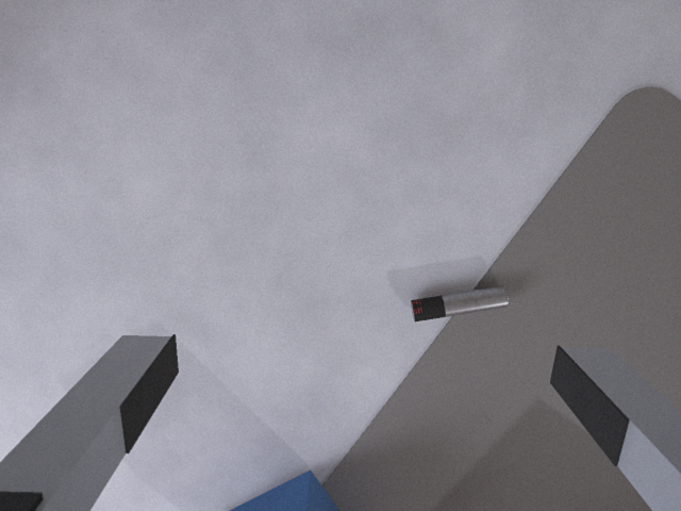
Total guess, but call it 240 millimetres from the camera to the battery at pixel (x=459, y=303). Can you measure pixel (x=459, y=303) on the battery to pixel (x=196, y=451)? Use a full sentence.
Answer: The straight-line distance between pixel (x=459, y=303) on the battery and pixel (x=196, y=451) is 162 millimetres.
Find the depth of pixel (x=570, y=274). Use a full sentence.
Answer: Seen from the camera, pixel (x=570, y=274) lies at a depth of 218 millimetres.
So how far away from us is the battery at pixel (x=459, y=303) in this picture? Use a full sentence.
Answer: In camera coordinates, the battery at pixel (x=459, y=303) has a depth of 212 millimetres.
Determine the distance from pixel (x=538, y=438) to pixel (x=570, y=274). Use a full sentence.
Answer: In the real scene, pixel (x=538, y=438) and pixel (x=570, y=274) are separated by 91 millimetres, point to point.
